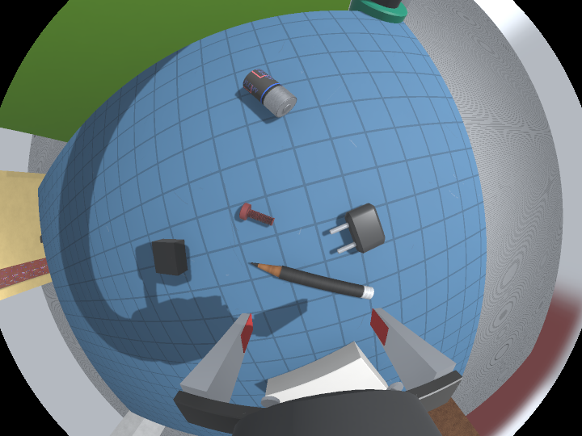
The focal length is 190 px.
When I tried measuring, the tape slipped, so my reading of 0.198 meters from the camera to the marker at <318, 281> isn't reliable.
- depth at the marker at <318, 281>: 0.166 meters.
